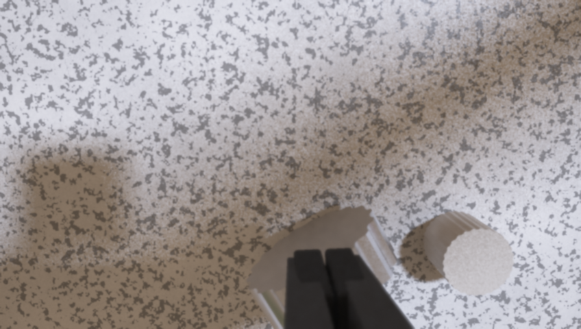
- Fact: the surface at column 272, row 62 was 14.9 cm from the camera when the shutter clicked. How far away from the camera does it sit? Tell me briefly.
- The range from the camera to the surface at column 272, row 62 is 14.9 cm.
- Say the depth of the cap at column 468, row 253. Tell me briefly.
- The cap at column 468, row 253 sits 13.9 cm from the camera.
